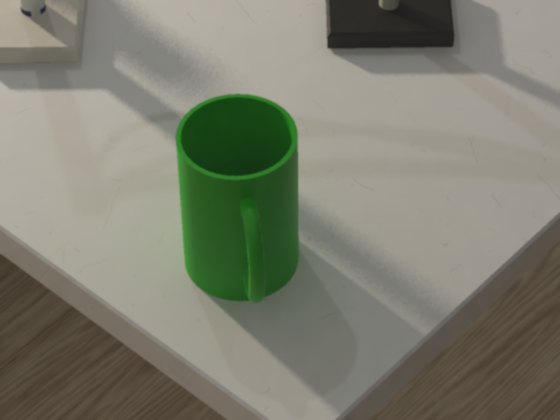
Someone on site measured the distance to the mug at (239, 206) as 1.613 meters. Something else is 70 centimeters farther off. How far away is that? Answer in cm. That would be 231.3 centimeters.
